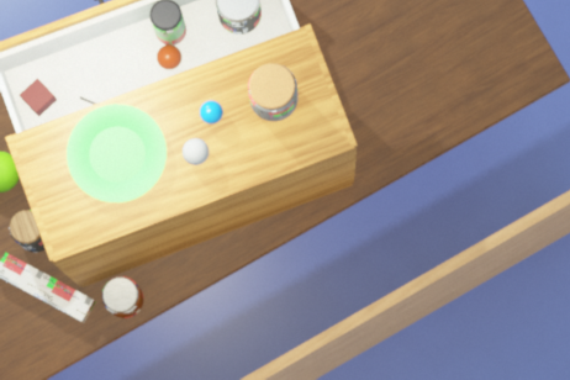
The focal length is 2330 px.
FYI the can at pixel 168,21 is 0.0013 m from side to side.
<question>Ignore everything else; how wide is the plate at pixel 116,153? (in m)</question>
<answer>0.16 m.</answer>
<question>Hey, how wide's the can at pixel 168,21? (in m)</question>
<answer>About 0.05 m, going by the photo. Is 0.0013 m a typo?</answer>
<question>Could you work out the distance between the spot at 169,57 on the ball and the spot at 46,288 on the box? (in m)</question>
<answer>0.53 m.</answer>
